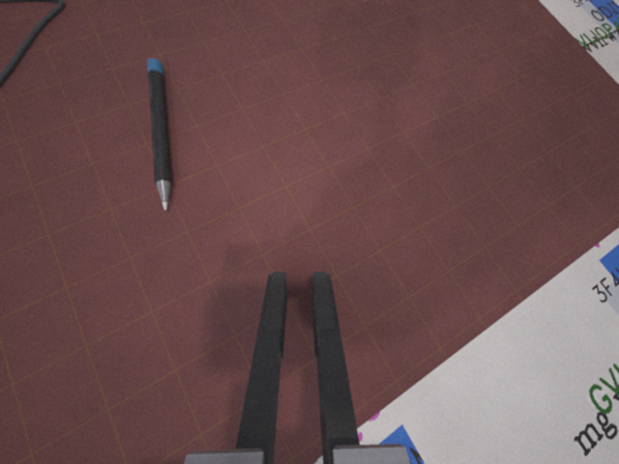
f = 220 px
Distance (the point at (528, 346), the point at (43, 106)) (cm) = 35.5
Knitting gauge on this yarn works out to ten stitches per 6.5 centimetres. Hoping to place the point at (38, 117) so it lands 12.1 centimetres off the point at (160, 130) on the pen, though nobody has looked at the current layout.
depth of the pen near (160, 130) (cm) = 14
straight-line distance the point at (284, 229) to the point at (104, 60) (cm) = 18.1
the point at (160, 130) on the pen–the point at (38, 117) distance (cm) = 8.2
